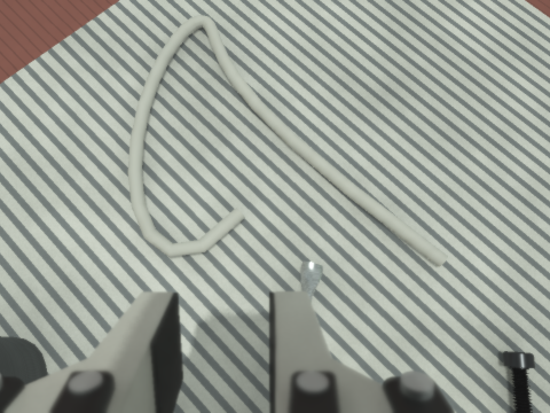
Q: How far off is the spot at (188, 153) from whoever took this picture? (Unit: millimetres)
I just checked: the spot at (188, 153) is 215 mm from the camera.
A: The camera is 215 mm from the spot at (188, 153).
